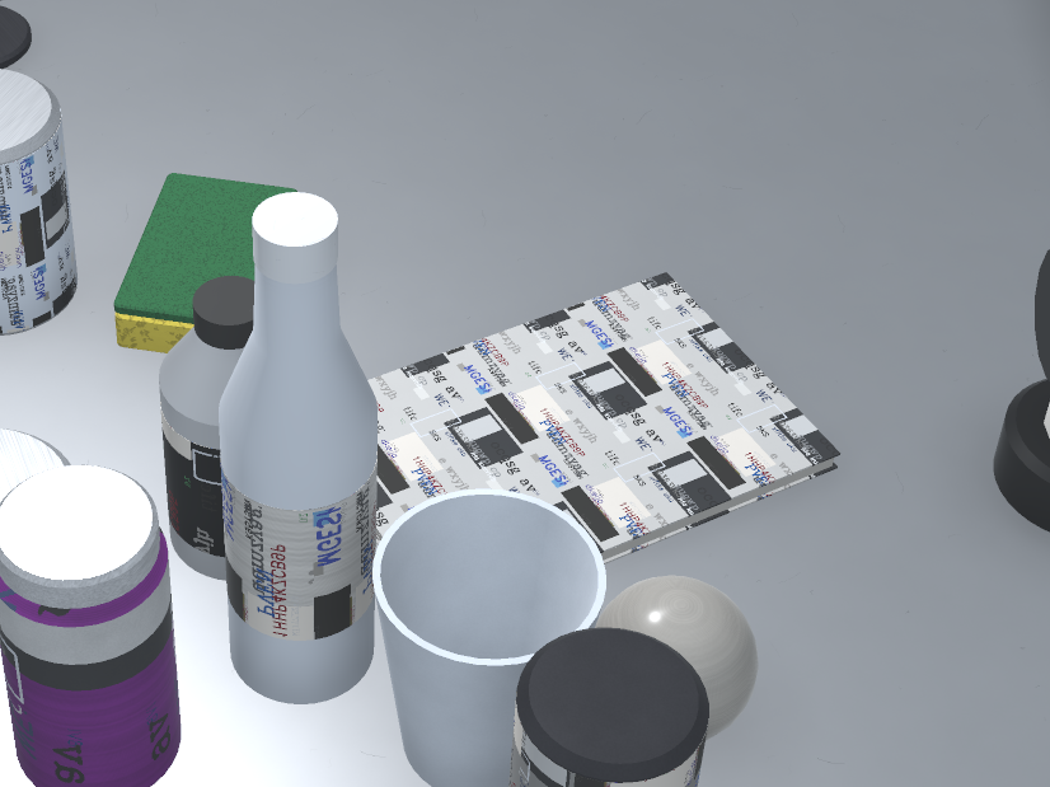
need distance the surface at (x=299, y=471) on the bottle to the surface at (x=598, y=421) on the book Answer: Roughly 9.4 inches
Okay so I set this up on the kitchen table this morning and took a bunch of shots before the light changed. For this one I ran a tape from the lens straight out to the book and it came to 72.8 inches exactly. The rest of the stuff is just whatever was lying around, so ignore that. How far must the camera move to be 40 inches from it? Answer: 32.8 inches
